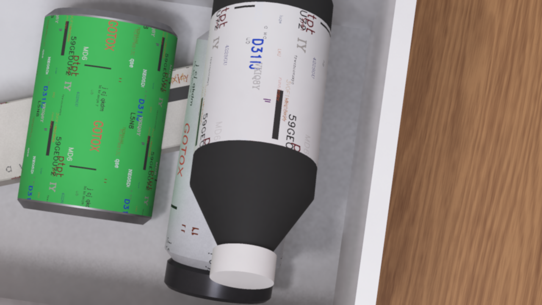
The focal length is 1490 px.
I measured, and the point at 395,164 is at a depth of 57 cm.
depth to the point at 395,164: 57 cm
